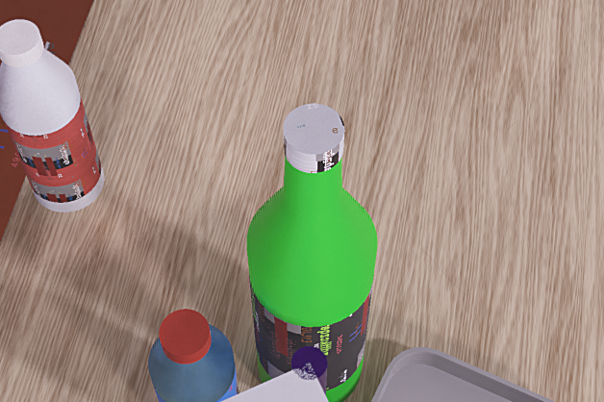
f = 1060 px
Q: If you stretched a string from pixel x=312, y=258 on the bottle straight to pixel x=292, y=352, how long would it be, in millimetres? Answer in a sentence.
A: I get 108 mm.
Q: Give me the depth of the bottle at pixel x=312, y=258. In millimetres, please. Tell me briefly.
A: 576 mm from the camera.
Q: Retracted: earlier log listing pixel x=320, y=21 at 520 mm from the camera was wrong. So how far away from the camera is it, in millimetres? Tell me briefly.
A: 936 mm.
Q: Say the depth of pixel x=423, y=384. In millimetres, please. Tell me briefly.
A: Depth: 762 mm.
